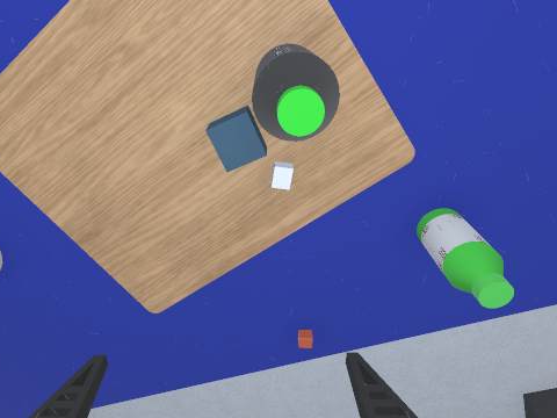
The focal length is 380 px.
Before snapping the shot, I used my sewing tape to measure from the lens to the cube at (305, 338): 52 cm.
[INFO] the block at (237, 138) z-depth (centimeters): 37.8
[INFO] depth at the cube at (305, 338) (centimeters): 52
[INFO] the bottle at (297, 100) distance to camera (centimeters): 23.8
